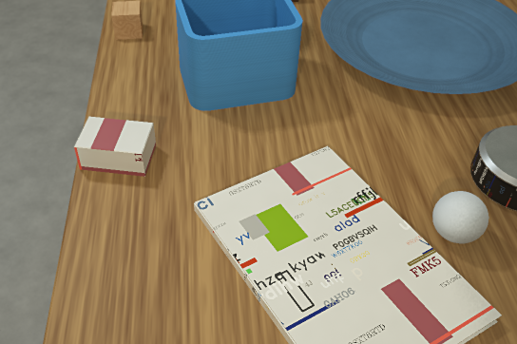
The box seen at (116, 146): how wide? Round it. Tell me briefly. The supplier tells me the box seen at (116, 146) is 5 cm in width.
5 cm

